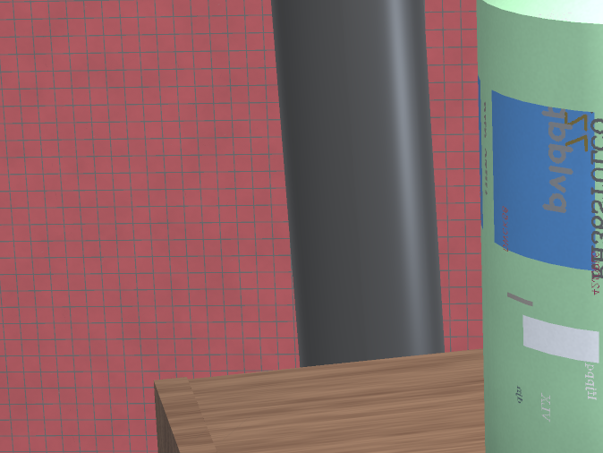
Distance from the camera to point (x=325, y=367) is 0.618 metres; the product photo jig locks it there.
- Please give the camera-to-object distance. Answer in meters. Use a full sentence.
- The range from the camera to point (x=325, y=367) is 0.618 metres.
